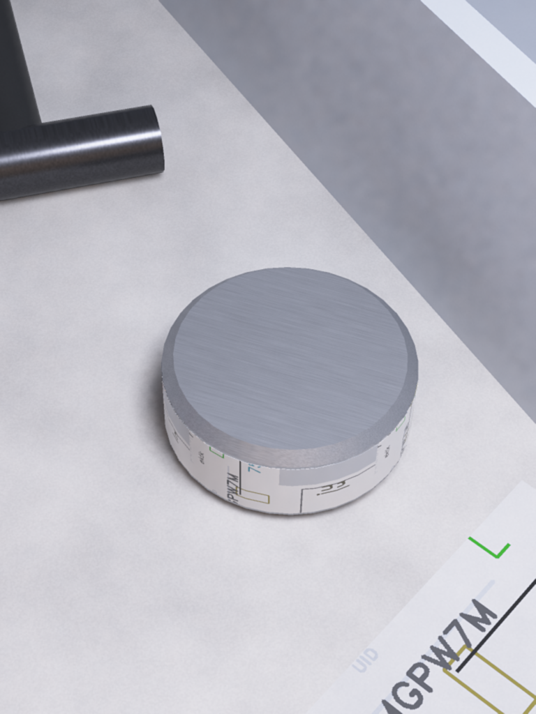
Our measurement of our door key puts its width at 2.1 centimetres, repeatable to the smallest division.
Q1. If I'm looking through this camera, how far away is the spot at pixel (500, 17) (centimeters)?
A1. 63.5 centimetres

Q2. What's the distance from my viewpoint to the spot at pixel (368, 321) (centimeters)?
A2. 47.9 centimetres

